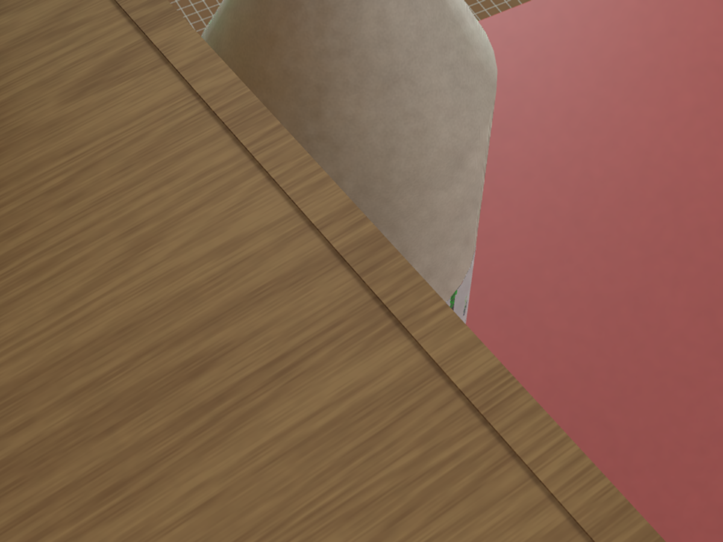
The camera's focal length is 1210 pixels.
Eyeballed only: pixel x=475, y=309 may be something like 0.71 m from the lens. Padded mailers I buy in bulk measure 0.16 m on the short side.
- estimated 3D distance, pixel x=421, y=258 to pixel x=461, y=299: 0.055 m
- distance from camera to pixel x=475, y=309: 0.575 m
